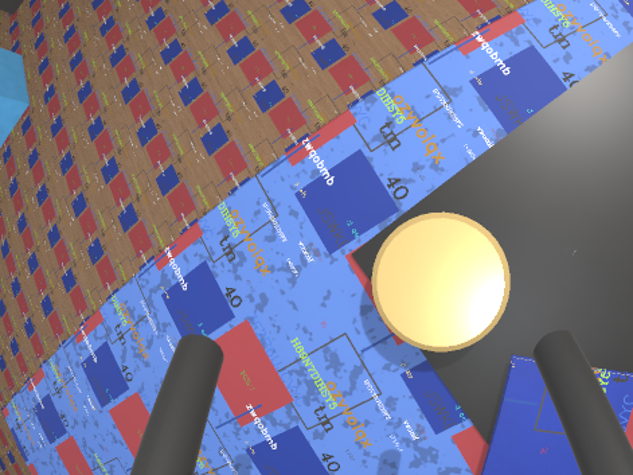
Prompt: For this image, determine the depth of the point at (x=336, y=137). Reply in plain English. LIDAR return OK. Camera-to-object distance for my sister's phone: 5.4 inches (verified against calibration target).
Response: I'd estimate 11.8 inches.

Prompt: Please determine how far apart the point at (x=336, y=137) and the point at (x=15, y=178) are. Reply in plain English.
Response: Somewhere around 92.1 inches.

